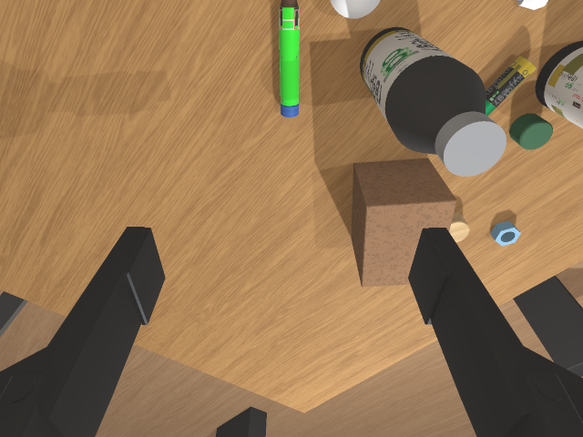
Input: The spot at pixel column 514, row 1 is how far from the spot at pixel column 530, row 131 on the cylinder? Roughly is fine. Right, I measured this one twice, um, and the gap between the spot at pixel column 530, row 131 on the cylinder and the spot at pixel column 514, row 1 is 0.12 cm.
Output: Roughly 0.12 m. The 0.12 cm figure must have the wrong number or unit.
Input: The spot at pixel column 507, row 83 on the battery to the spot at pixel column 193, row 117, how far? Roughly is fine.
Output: 0.29 m
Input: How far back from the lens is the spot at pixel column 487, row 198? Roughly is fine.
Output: 0.41 m
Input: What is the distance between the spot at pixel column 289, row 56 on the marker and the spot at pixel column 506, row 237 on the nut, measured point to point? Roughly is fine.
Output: 0.34 m
